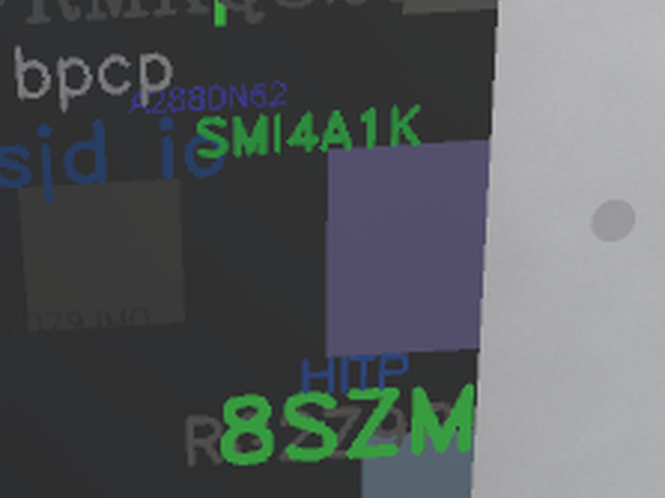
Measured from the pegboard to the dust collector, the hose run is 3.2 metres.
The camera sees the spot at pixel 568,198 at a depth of 0.209 metres.
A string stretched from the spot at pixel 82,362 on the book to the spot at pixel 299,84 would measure 0.052 metres.
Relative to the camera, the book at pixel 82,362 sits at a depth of 0.183 metres.
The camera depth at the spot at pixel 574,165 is 0.207 metres.
